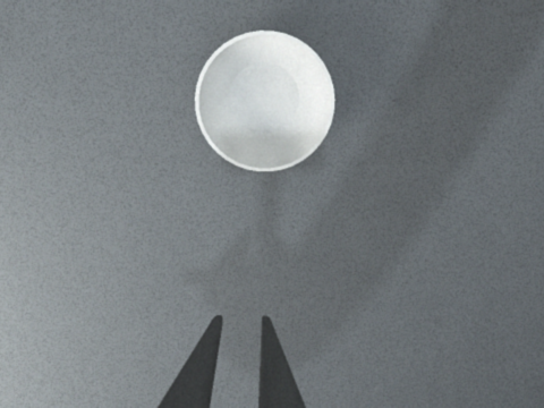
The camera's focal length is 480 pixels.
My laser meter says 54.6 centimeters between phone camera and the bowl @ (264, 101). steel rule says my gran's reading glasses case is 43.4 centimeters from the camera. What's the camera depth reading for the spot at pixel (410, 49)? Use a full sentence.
The z-distance from the camera to the spot at pixel (410, 49) is 53.6 centimeters.
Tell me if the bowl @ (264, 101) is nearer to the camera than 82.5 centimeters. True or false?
True
